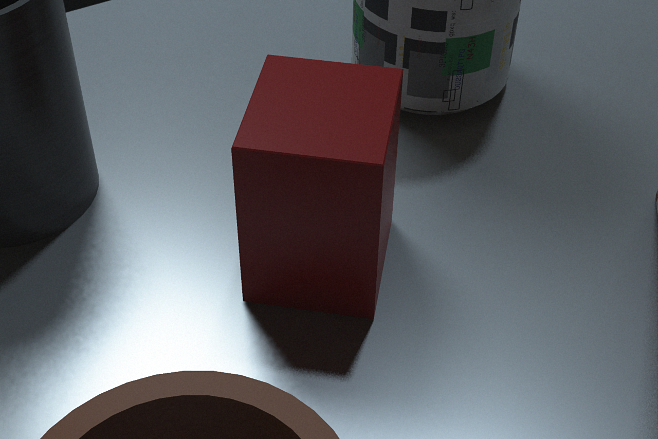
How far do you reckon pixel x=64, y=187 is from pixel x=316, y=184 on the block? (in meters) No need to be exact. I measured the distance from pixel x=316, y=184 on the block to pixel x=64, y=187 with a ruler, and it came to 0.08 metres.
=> 0.08 metres
